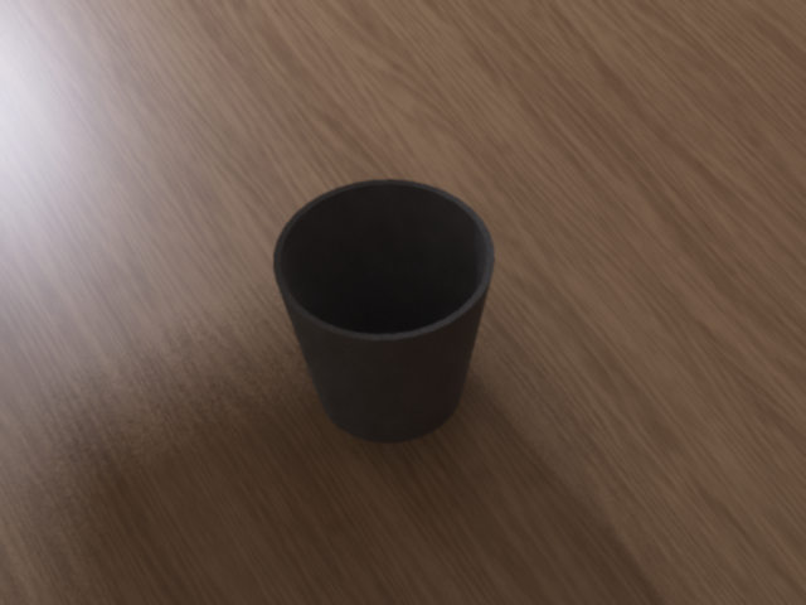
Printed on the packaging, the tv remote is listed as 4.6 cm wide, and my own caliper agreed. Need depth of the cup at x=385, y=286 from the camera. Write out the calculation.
True size ≈ 8.5 cm
Opposite edges: (276, 282), (477, 332)
Size in the image = √((477 − 276)² + (332 − 282)²) = 207 px
Focal length ≈ 1990 px
Distance = focal length × true size ÷ size in the image = 1990 × 8.5 ÷ 207 = 81.7 cm
